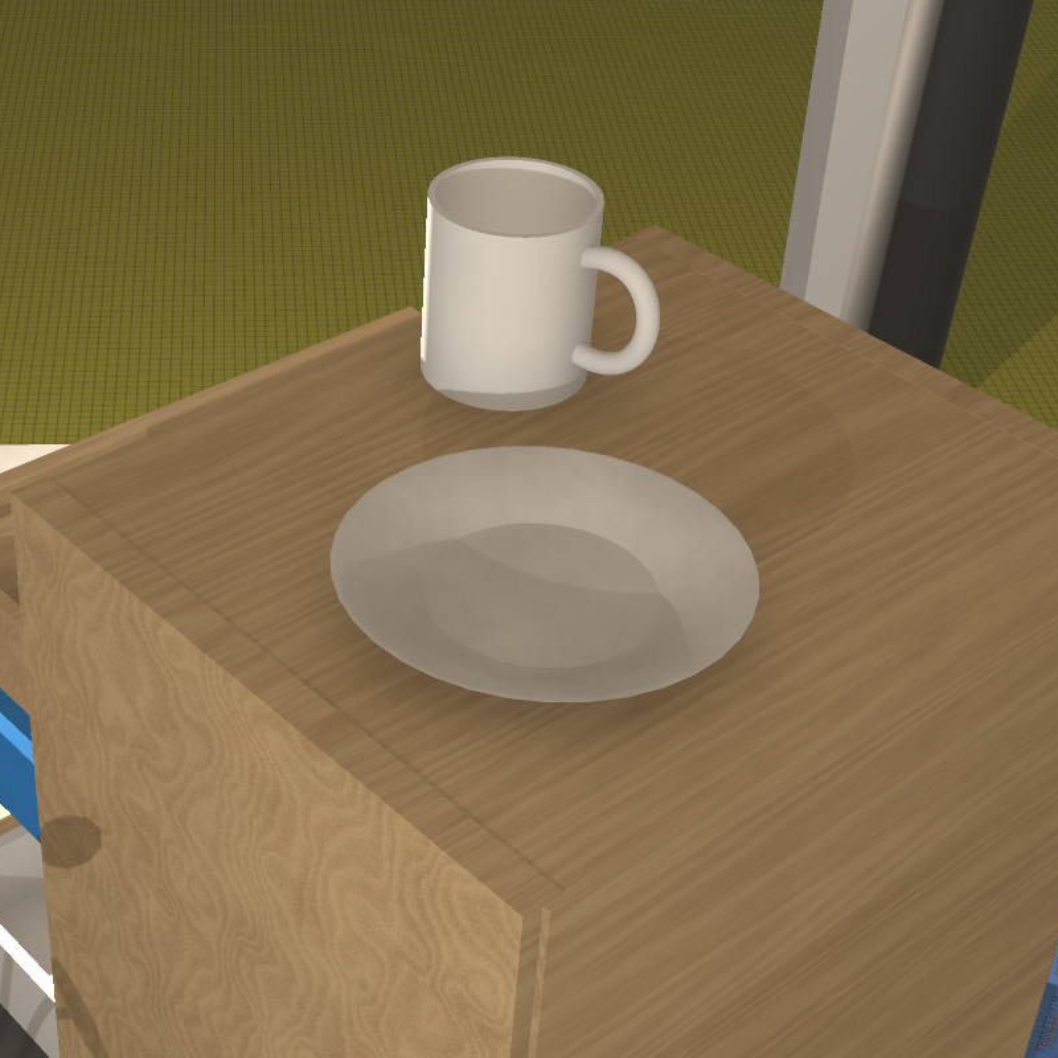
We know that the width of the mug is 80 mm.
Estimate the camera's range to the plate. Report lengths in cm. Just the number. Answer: 68.3
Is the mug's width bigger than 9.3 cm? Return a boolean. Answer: false
